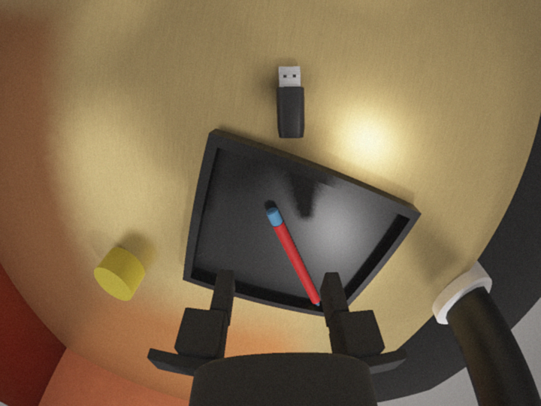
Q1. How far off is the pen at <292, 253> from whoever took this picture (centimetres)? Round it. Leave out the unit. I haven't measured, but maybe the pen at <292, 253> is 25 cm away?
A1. 16

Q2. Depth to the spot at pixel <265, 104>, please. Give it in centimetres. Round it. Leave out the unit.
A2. 13

